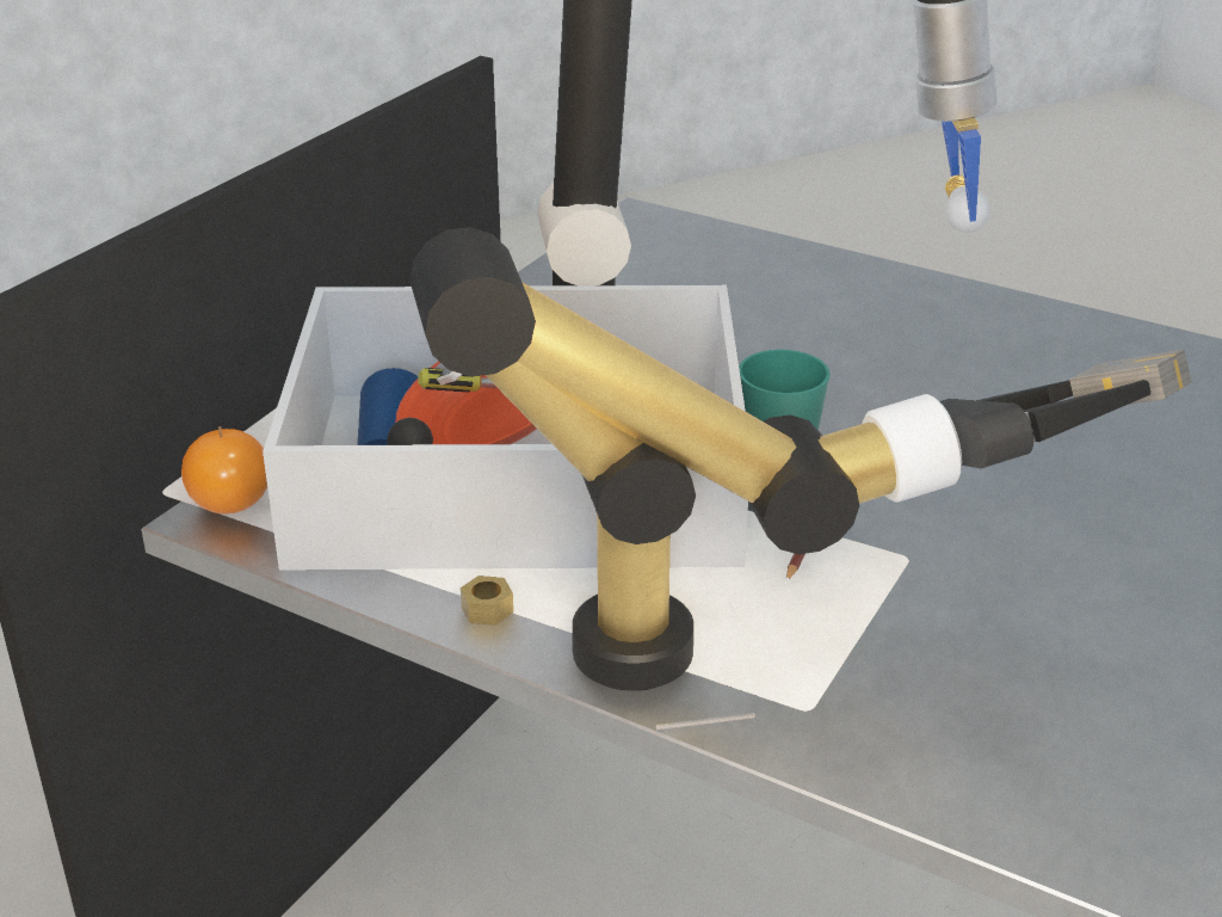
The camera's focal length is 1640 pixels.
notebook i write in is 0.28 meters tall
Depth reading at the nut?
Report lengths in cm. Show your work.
Actual size ≈ 4.2 cm
Endpoints: (461, 600), (512, 600)
Size in the image = 512 - 461 = 51 px
Distance from the camera = focal length * actual size / size in the image = 1640 * 4.2 / 51 = 135.1 cm
